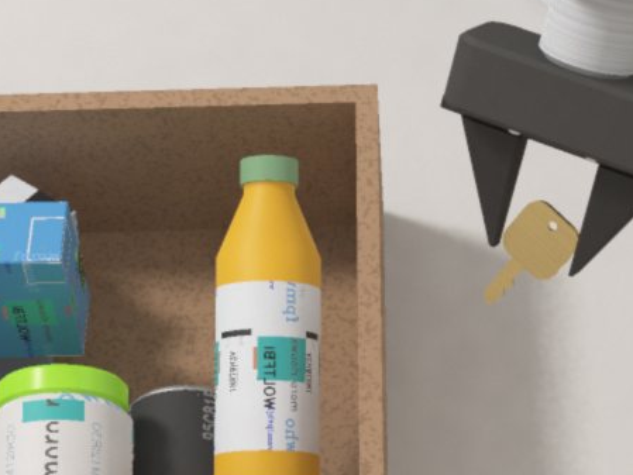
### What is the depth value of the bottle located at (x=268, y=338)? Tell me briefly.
Estimated at 135.7 cm.

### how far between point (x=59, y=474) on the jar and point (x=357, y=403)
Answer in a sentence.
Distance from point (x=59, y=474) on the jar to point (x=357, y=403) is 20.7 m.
About 20.7 cm, going by the photo. Is 20.7 m a typo?

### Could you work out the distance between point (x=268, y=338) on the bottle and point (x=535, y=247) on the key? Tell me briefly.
I get 27.5 cm.

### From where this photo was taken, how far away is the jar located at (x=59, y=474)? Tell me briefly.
133.3 cm.

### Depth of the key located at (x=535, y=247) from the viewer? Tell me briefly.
111.1 cm.

